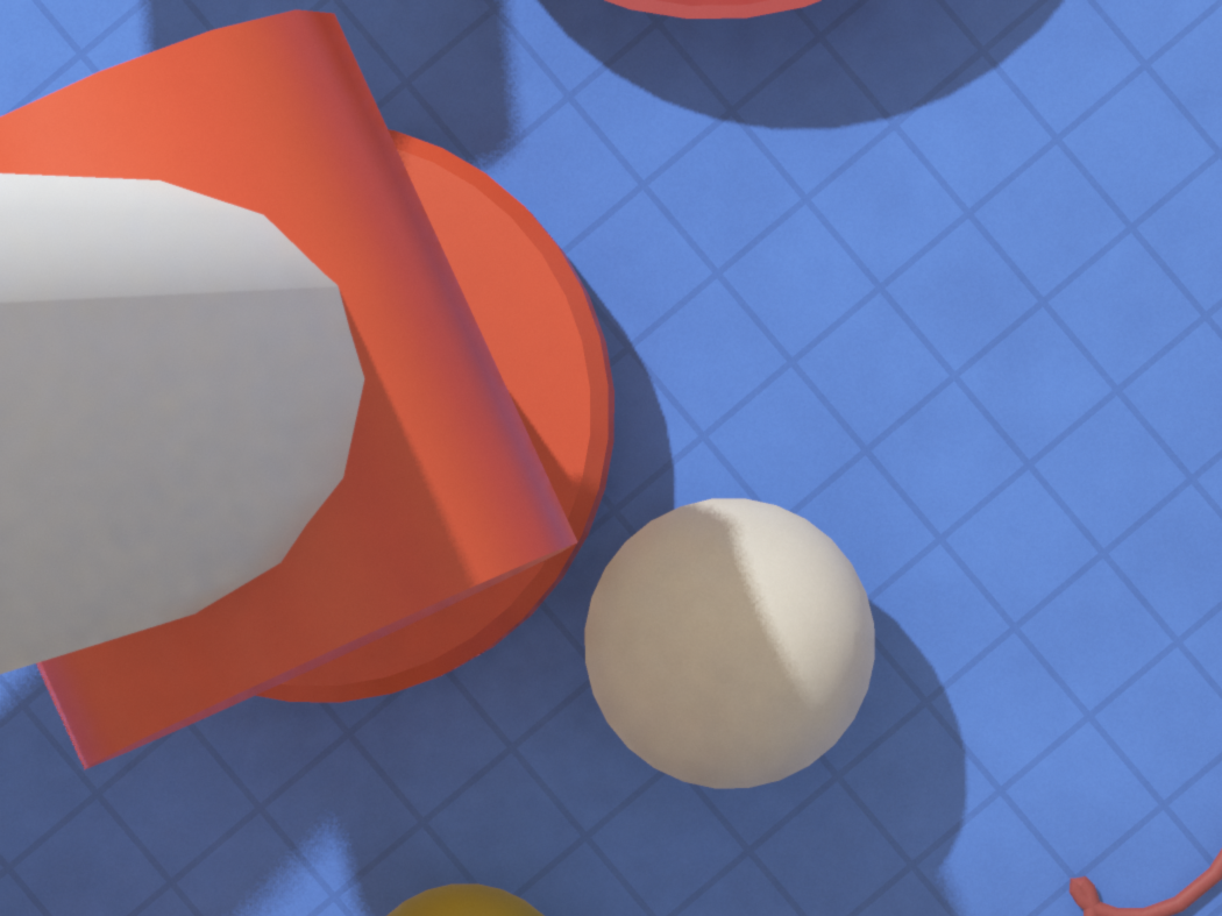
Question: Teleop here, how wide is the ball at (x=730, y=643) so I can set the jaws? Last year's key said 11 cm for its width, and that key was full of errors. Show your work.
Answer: Depth ≈ 92.1 cm
Edge pixels: (585, 643), (873, 643)
Size in the image = 873 − 585 = 288 px
Focal length ≈ 4070 px
Physical size = depth × size in the image / focal length = 92.1 × 288 / 4070 = 6.5 cm
